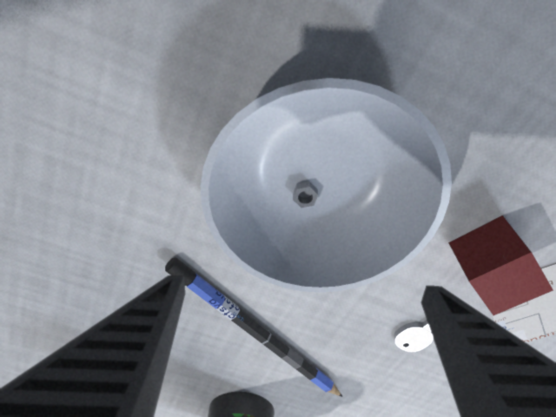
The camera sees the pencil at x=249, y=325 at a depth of 8.6 inches.
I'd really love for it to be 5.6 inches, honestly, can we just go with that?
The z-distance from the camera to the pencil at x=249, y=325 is 8.6 inches.
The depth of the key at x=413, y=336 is 8.9 inches.
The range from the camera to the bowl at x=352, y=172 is 6.7 inches.
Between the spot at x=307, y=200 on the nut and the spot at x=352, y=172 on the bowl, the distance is 0.9 inches.
